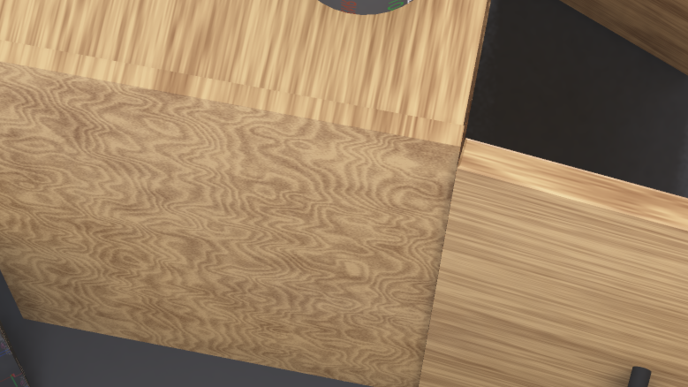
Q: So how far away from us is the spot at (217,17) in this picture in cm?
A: 103
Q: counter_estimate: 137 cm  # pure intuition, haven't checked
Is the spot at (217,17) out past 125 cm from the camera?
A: No.
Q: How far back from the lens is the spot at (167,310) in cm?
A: 138
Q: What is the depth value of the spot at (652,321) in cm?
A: 114
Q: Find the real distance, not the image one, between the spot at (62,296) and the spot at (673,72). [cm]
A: 42
